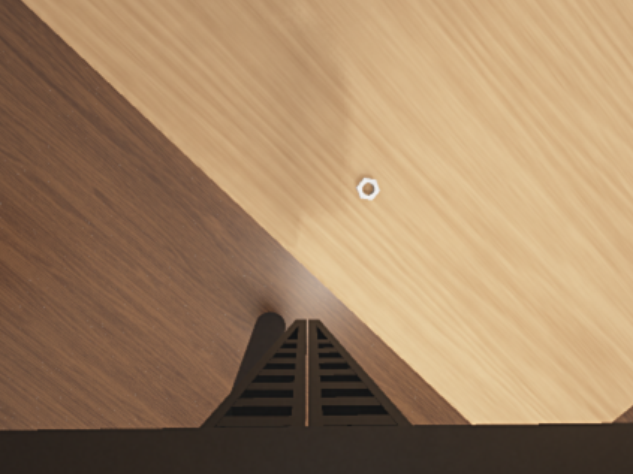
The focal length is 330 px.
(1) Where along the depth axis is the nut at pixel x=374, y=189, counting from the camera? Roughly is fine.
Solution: 16 cm.
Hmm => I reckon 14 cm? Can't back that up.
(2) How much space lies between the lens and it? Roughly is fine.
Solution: 16 cm.
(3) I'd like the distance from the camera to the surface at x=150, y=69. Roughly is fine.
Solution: 15 cm.
